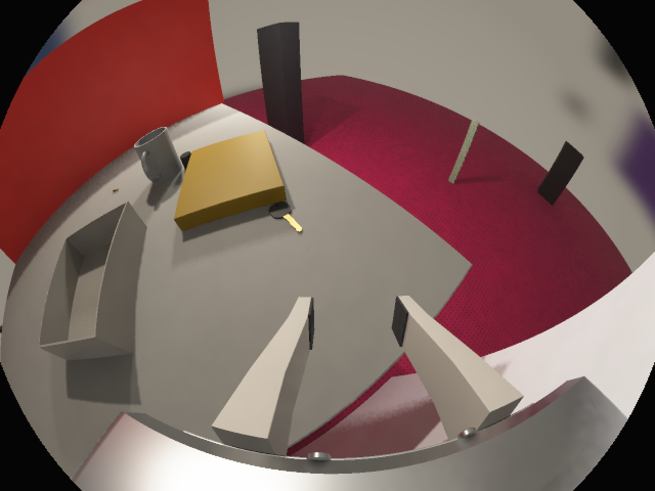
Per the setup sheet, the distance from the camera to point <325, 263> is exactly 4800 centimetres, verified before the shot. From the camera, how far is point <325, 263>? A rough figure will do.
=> About 23 centimetres, going by the photo. Is 4800 centimetres a typo?
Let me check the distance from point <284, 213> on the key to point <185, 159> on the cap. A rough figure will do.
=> 26 centimetres
